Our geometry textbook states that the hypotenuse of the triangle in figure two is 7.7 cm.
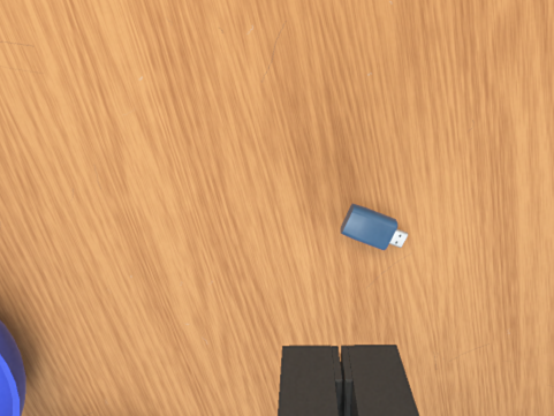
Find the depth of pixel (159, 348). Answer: 24 cm
